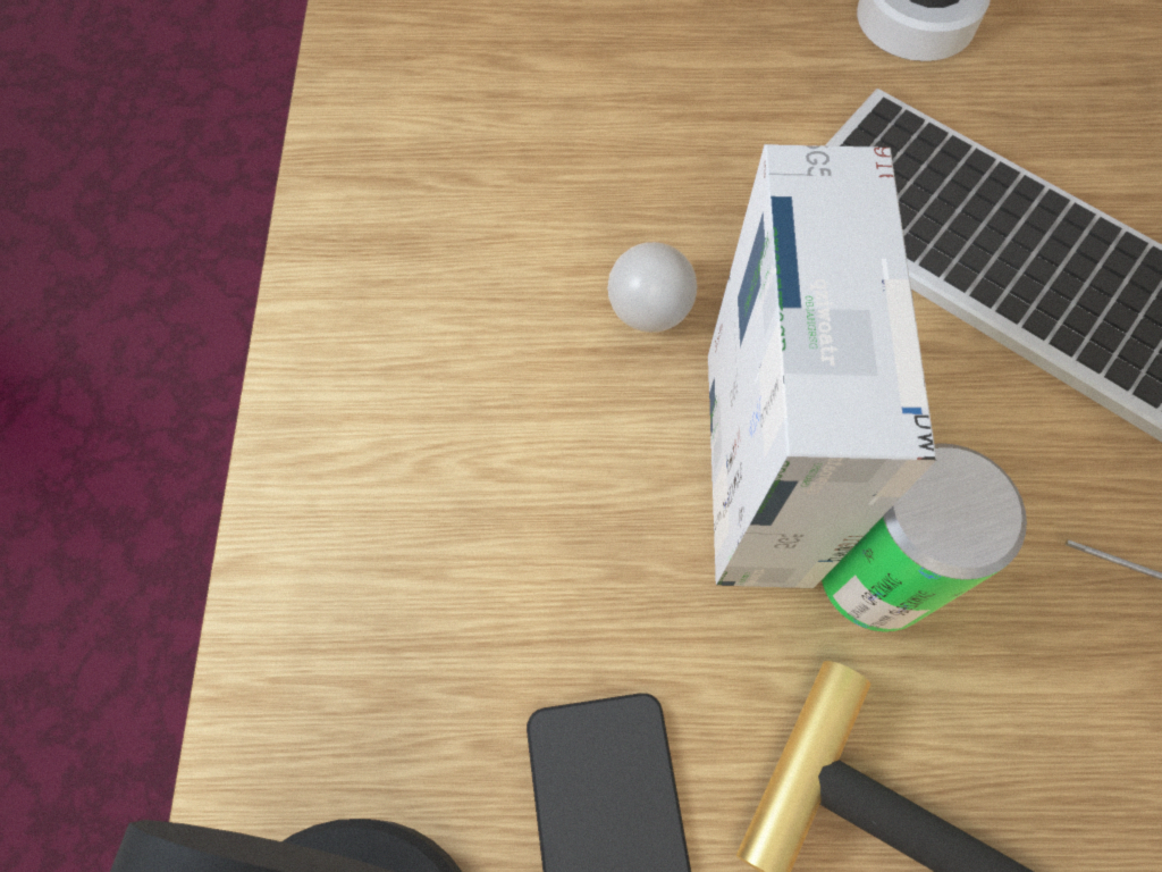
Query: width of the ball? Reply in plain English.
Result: 5.4cm or so.
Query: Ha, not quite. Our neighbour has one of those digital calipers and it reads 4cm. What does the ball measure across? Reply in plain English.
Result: 4cm wide.
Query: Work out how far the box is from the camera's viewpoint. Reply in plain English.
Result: 25.6cm from the camera.
